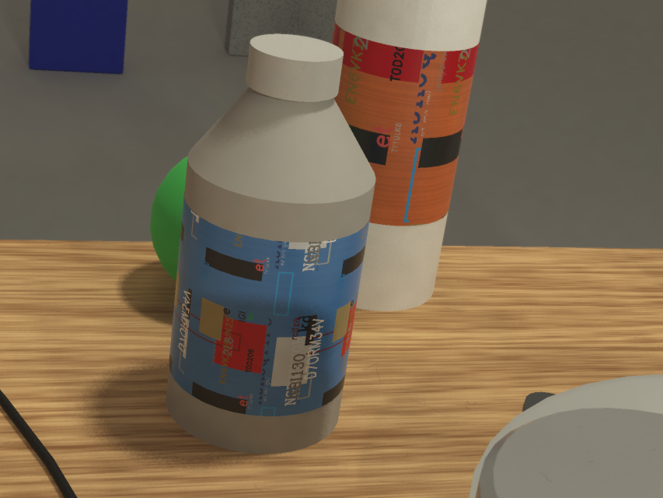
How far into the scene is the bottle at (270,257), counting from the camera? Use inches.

15.5in

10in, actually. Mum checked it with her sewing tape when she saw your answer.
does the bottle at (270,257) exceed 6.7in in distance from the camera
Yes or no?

Yes

